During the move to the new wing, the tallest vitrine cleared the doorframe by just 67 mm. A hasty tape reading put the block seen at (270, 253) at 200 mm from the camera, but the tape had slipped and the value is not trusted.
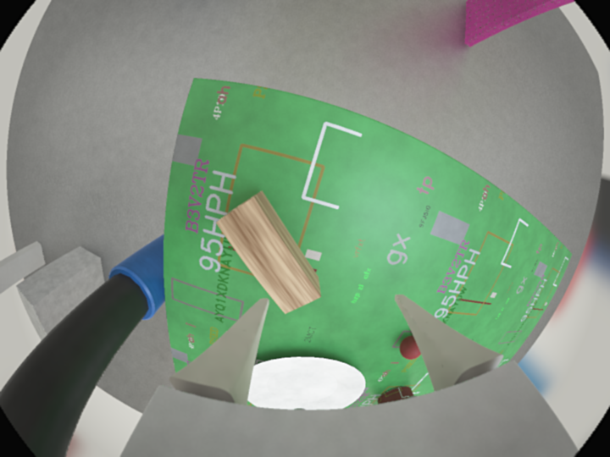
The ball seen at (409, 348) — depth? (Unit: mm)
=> Roughly 248 mm.
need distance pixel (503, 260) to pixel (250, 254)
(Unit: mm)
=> I'd say 367 mm.
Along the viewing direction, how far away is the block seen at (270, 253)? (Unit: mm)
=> It's 188 mm away.
